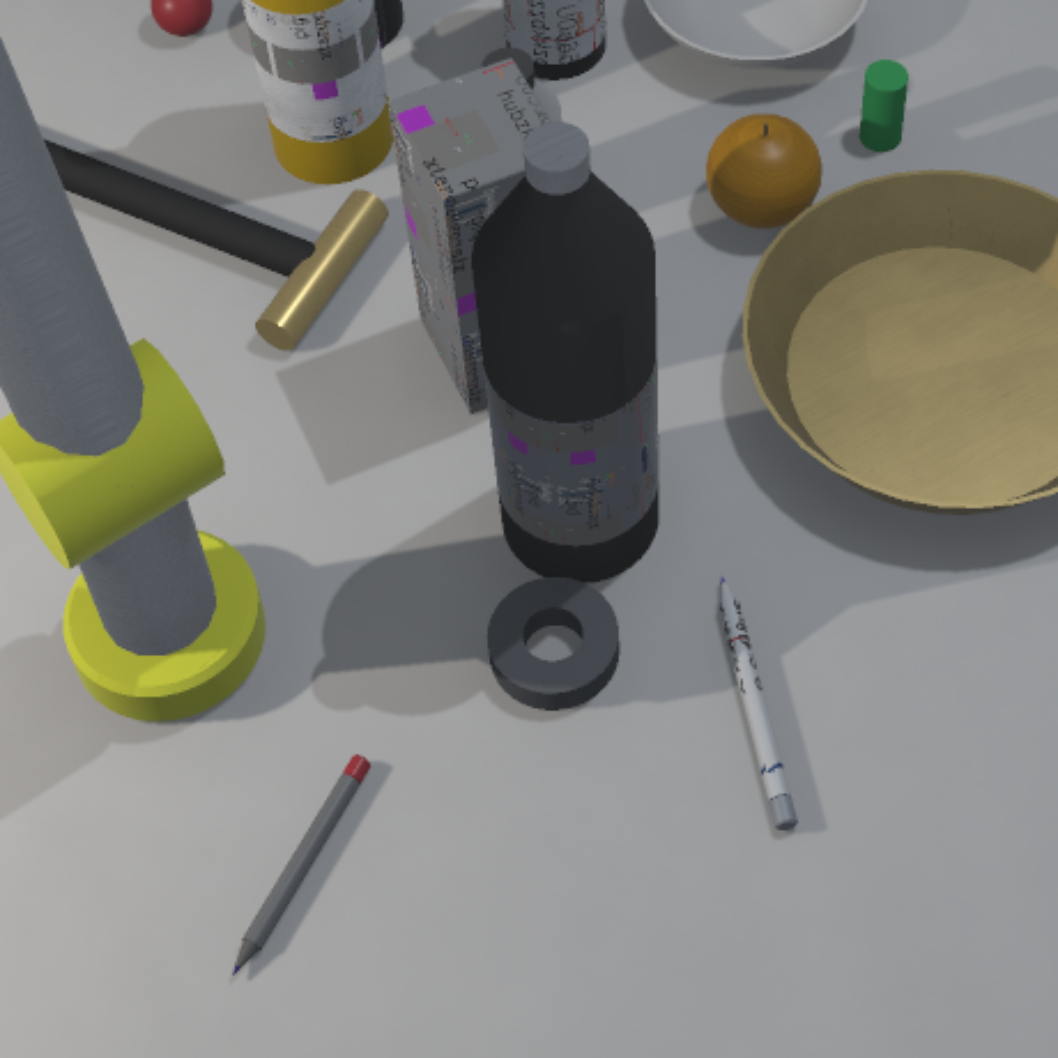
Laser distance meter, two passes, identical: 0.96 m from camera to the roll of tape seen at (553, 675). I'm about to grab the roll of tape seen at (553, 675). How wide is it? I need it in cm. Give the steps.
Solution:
Depth ≈ 96.0 cm, as given
Edge pixels: (488, 644), (617, 644)
Size in pixels = 617 - 488 = 129 px
Focal length ≈ 2270 px
Real size = depth × size in pixels / focal length = 96.0 × 129 / 2270 = 5.5 cm
